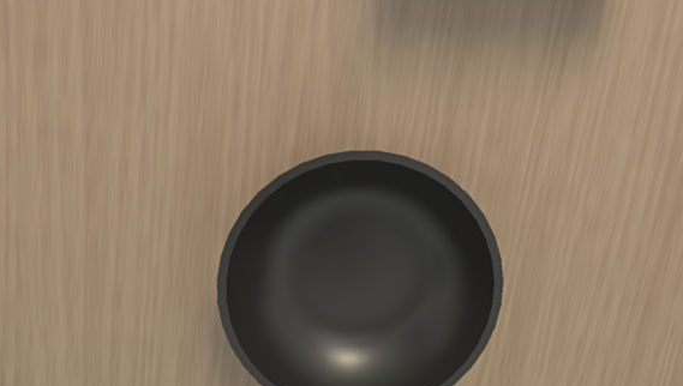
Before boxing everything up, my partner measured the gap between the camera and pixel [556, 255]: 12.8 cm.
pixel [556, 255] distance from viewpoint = 12.8 cm
